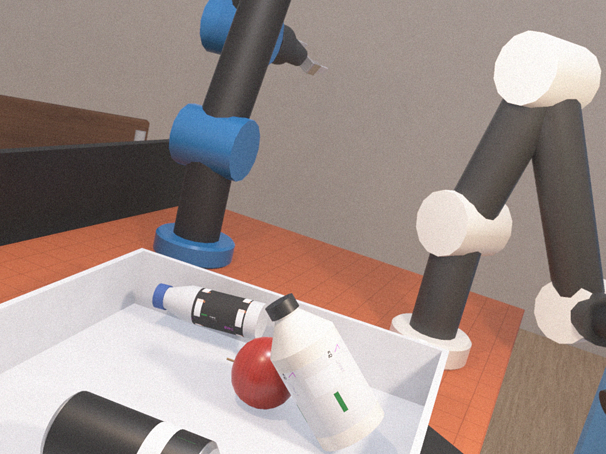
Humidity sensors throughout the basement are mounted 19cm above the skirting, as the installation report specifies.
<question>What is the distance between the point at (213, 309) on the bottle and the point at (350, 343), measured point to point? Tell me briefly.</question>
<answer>My estimate is 16.5cm.</answer>
